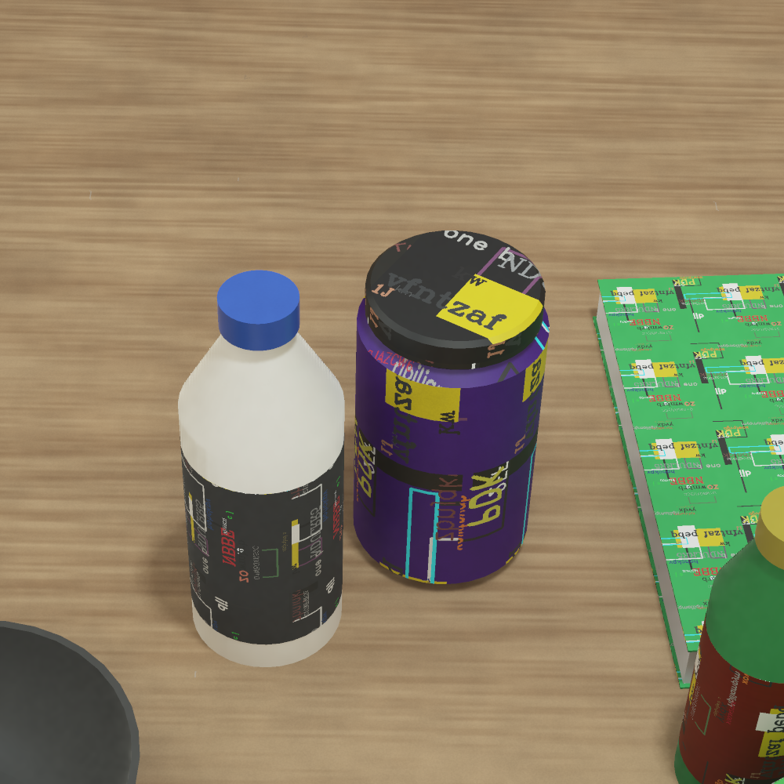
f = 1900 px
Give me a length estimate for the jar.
The longest visible dimension of the jar is 154 mm.
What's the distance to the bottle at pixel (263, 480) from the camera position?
The camera depth at the bottle at pixel (263, 480) is 711 mm.
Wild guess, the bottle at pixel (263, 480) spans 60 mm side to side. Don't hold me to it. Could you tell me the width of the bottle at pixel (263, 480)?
The bottle at pixel (263, 480) measures 62 mm across.
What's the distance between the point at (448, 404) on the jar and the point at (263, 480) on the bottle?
The straight-line distance between the point at (448, 404) on the jar and the point at (263, 480) on the bottle is 81 mm.
